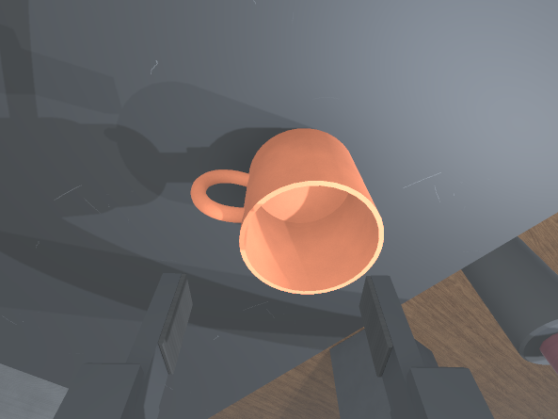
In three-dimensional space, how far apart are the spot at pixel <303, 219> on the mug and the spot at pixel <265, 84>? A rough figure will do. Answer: Around 12 centimeters, point to point.
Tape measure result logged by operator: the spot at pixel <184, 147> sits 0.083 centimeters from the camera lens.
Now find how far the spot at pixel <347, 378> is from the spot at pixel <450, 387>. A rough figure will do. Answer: Just about 146 centimeters.
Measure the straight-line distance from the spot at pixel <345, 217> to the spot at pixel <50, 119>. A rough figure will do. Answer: ~24 centimeters
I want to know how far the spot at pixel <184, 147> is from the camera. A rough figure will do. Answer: That 0.083 centimeters doesn't fit this picture. I'd estimate 25 centimeters.
